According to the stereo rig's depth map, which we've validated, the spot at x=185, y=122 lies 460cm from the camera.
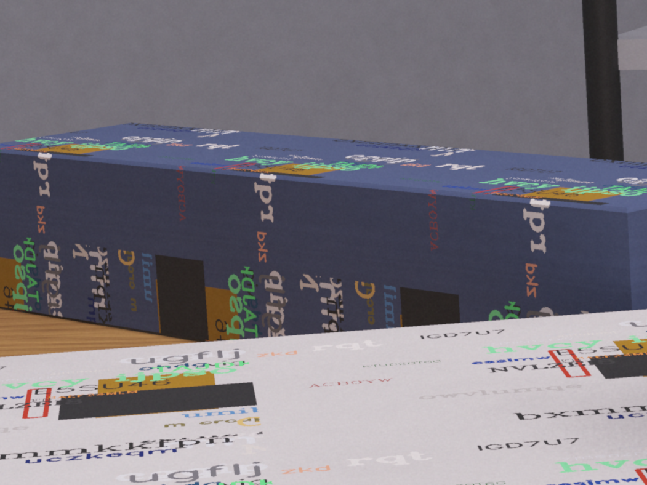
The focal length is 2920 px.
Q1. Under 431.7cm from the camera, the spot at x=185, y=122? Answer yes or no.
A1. no

